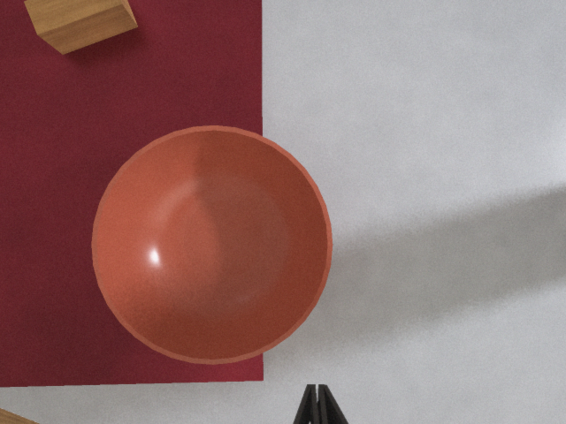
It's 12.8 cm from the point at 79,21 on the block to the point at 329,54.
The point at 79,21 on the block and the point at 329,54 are 12.8 cm apart.
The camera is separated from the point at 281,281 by 18 cm.
